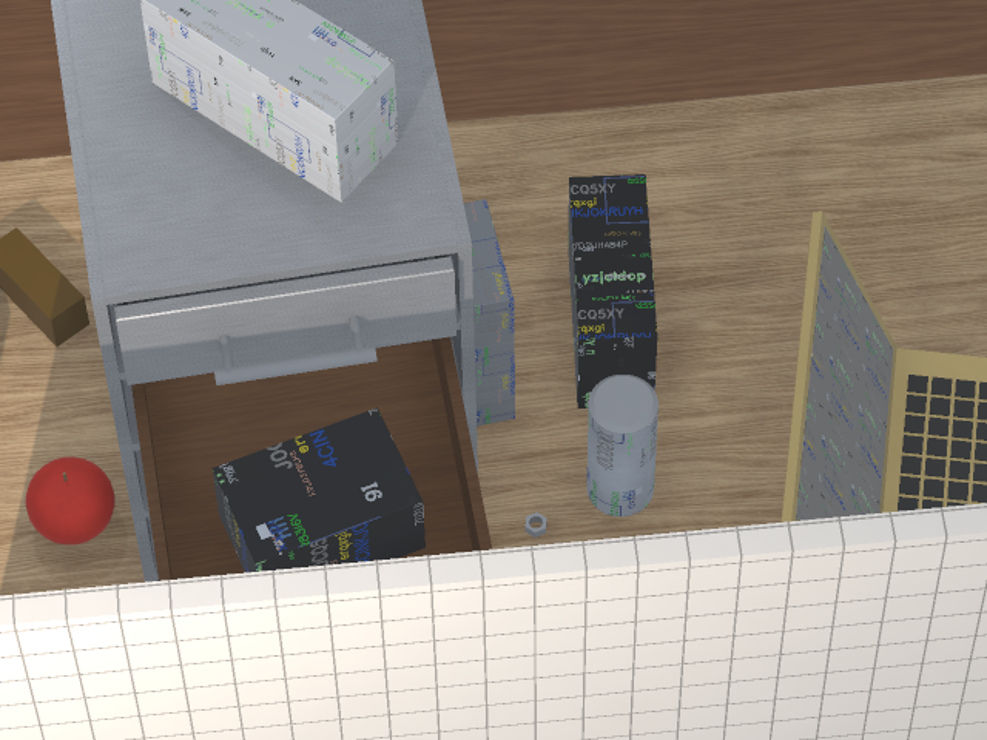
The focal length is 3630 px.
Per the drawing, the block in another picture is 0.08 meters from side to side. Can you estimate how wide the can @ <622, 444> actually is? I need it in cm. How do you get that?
Depth: about 278.1 cm
Edge pixels: (587, 444), (655, 446)
Span in the image = sqrt((655 - 587)^2 + (446 - 444)^2) = 68 px
Physical span = depth * span in the image / focal length = 278.1 * 68 / 3630 = 5.2 cm
